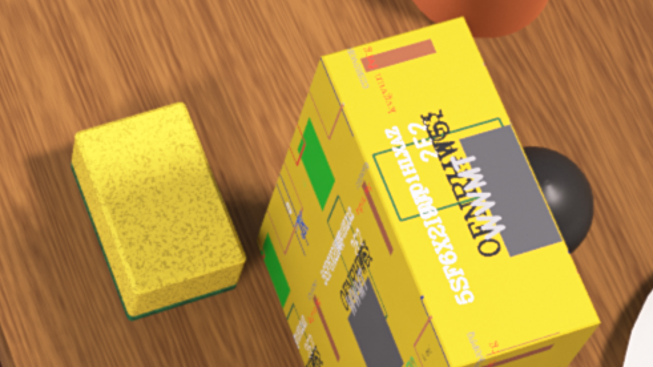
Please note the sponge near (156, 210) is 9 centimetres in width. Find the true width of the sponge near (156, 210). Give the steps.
Real size: about 9.0 cm (given)
Answer: 9.0 cm
